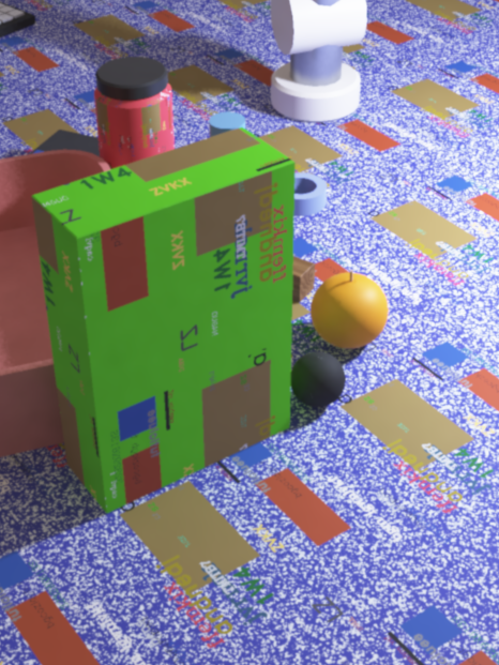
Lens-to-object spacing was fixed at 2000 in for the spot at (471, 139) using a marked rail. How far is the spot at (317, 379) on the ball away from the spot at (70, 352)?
roughly 8.1 in
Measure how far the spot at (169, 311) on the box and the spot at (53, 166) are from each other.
Around 15.2 in.
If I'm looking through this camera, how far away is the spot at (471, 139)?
That 2000 in doesn't fit this picture. I'd estimate 49.5 in.
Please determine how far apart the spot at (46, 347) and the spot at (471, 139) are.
It comes to 21.4 in.
